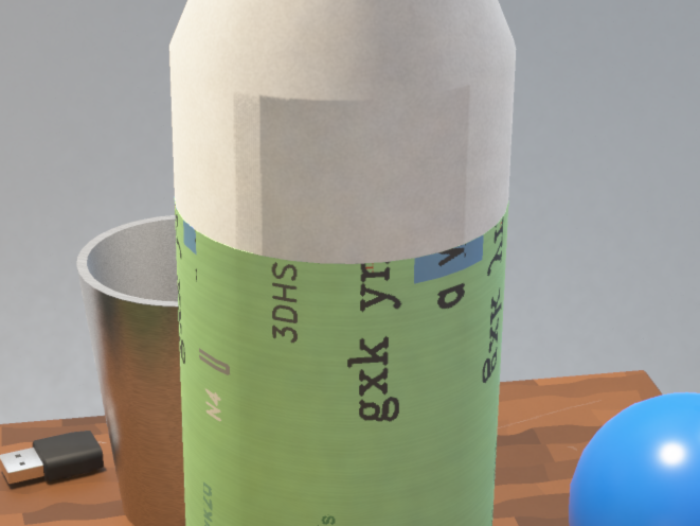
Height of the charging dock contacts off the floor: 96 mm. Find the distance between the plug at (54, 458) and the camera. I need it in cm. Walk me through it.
Actual size ≈ 3.3 cm
Edge pixels: (2, 469), (101, 447)
Apparent size = √((101 − 2)² + (469 − 447)²) = 101 px
Focal length ≈ 1660 px
Depth = focal length × actual size / apparent size = 1660 × 3.3 / 101 = 54.2 cm
